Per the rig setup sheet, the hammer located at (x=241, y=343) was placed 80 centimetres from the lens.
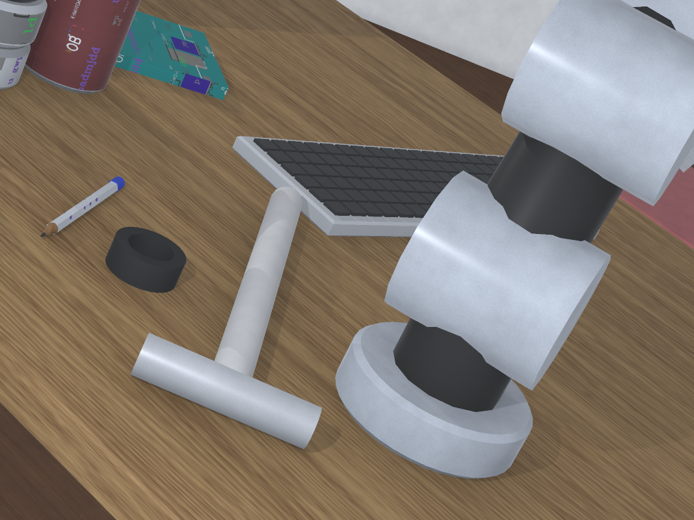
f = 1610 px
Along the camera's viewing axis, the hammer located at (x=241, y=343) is 80 centimetres out.
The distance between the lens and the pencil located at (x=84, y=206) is 89.2 centimetres.
